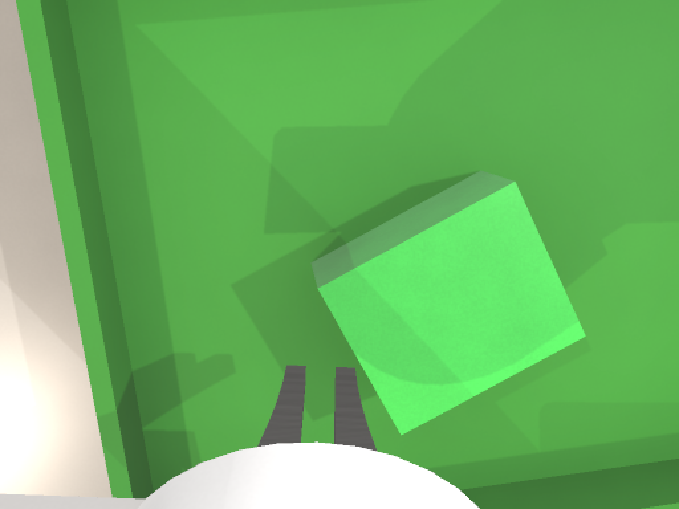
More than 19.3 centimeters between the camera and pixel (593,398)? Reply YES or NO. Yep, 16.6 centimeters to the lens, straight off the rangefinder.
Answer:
NO
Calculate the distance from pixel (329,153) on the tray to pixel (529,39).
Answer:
5.1 centimeters
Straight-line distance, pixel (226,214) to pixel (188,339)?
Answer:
3.1 centimeters
